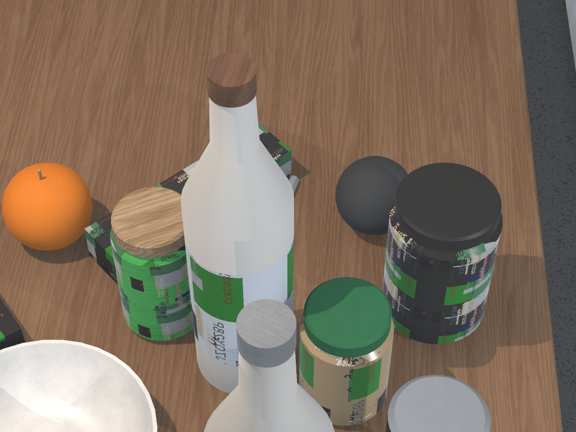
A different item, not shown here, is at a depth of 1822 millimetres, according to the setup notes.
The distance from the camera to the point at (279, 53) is 1172 millimetres.
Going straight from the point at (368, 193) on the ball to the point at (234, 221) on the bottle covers 228 millimetres.
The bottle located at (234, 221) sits 769 millimetres from the camera.
